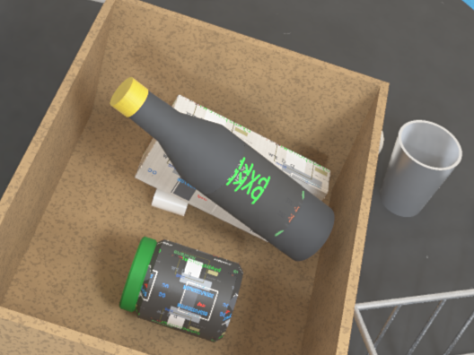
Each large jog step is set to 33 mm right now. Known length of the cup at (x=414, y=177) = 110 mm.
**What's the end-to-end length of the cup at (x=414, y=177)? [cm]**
11

